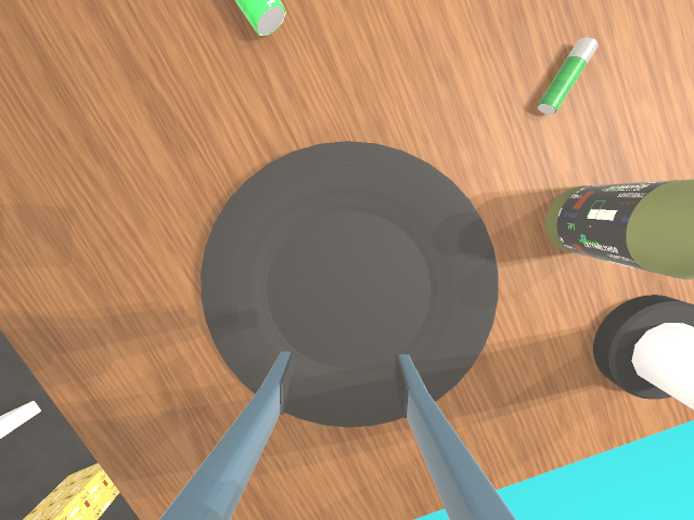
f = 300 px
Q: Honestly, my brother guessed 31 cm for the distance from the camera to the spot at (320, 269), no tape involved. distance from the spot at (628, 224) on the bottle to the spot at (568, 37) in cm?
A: 15.4 cm
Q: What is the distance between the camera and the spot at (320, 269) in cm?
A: 26.1 cm
